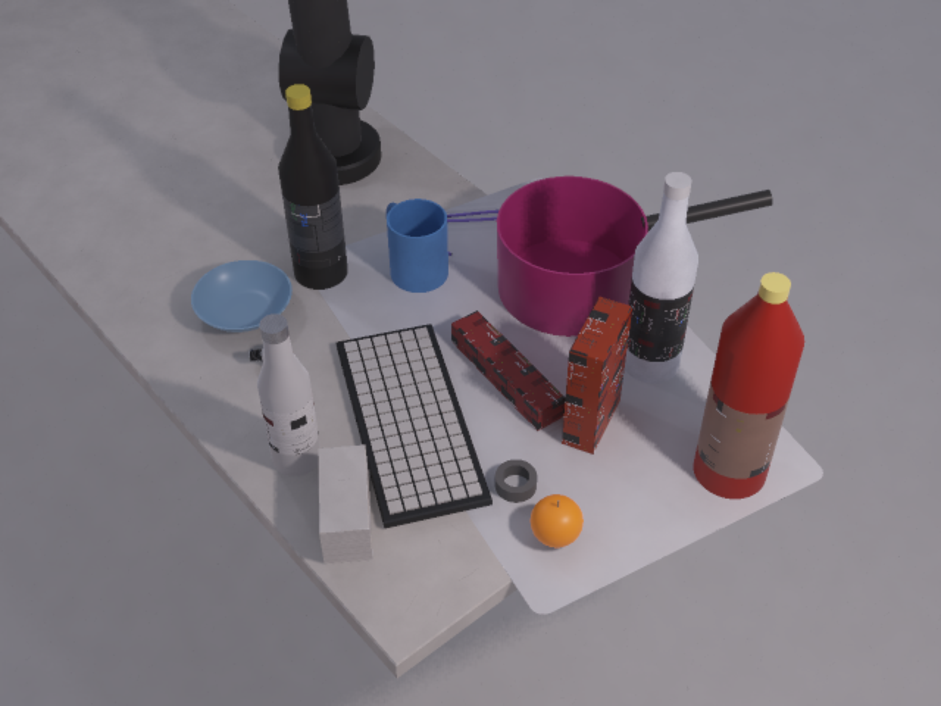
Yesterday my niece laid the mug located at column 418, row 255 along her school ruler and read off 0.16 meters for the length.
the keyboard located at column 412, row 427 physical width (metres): 0.16
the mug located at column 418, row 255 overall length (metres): 0.16
